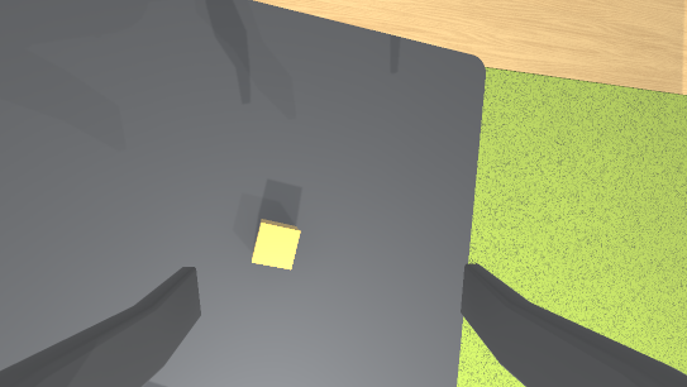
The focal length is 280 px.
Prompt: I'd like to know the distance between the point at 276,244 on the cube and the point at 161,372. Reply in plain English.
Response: Somewhere around 133 mm.

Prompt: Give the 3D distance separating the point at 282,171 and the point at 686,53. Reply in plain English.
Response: Somewhere around 2070 mm.

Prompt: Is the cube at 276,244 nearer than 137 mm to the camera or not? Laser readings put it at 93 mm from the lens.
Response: yep

